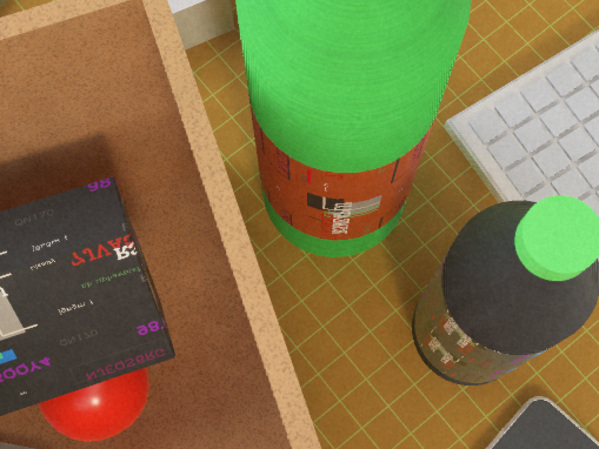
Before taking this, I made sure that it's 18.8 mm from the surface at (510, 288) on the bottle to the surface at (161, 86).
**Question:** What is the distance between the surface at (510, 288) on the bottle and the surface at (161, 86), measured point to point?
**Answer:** I think there's been a mix-up: it looks like 18.8 centimetres, not 18.8 mm.

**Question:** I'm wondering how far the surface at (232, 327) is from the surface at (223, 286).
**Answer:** 2.5 centimetres

